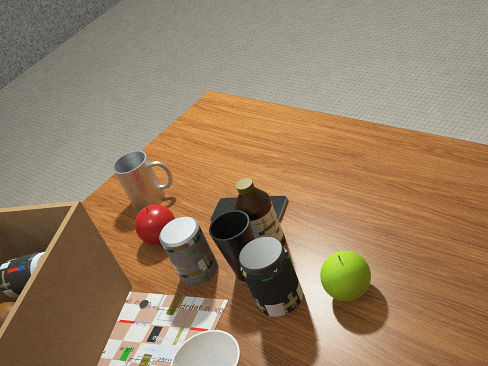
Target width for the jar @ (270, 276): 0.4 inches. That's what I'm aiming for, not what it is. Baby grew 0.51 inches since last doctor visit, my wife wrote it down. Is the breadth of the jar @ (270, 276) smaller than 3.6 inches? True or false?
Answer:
true
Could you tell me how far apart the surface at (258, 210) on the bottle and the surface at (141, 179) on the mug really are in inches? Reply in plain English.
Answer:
The Euclidean distance from the surface at (258, 210) on the bottle to the surface at (141, 179) on the mug measures 13.4 inches.
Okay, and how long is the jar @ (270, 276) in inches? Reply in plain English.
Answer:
The true length of the jar @ (270, 276), not its pixel size, is 5.2 inches.
